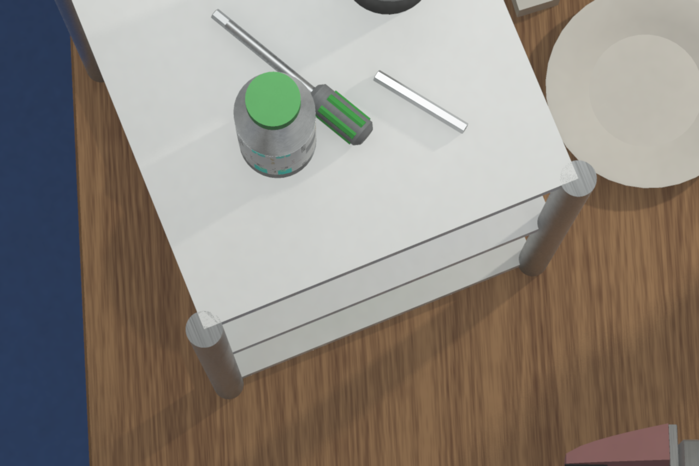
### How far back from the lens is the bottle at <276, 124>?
roughly 1.64m

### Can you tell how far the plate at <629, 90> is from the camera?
roughly 2.2m

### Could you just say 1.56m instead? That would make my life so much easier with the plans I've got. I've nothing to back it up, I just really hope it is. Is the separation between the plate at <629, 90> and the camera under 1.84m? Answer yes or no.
no

